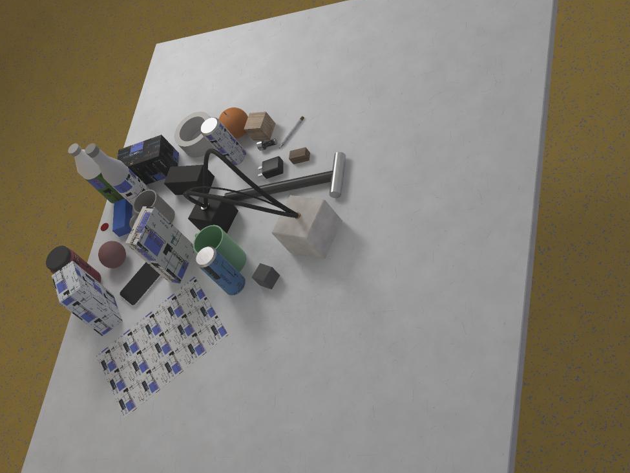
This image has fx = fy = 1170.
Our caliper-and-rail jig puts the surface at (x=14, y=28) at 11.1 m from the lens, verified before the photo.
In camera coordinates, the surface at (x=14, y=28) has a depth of 11.1 m.
